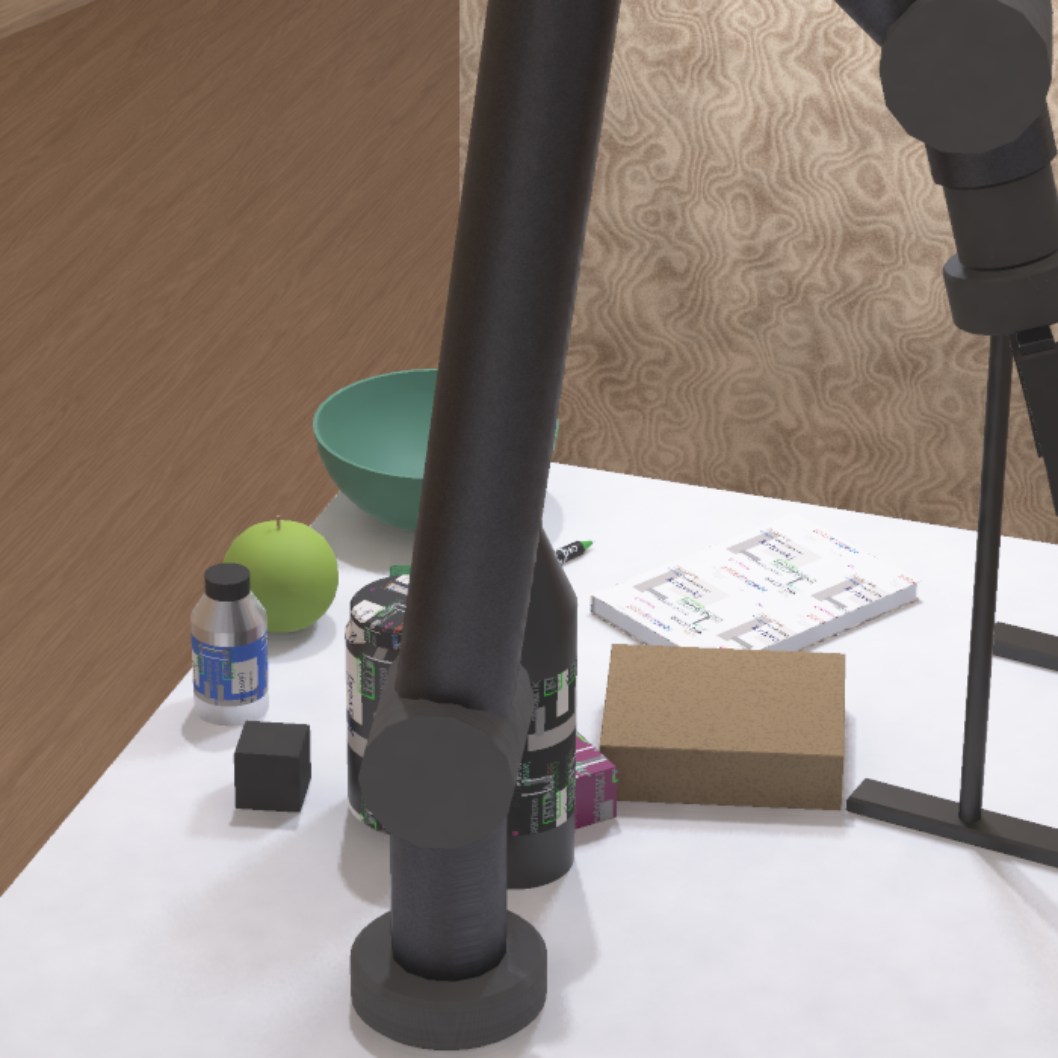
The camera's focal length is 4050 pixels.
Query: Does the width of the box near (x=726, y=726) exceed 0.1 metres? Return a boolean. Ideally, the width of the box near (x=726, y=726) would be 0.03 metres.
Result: True
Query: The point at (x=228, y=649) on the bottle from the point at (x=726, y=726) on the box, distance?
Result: 0.33 metres
